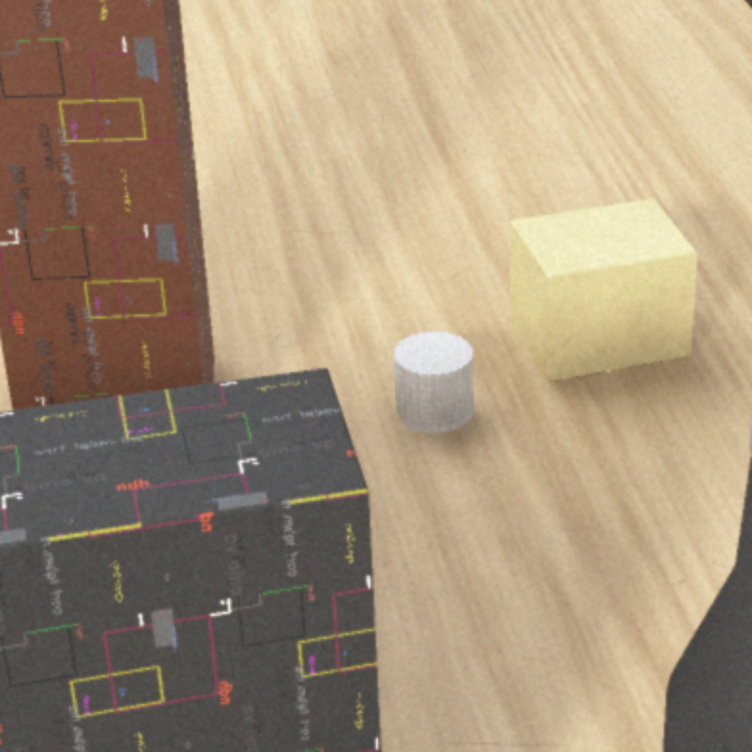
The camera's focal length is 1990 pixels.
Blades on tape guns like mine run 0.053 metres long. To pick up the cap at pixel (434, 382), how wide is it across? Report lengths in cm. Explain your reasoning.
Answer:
Distance ≈ 80.1 cm
Edges: (396, 382), (472, 382)
Span in the image = 472 - 396 = 76 px
Real span = distance × span in the image / focal length = 80.1 × 76 / 1990 = 3.1 cm
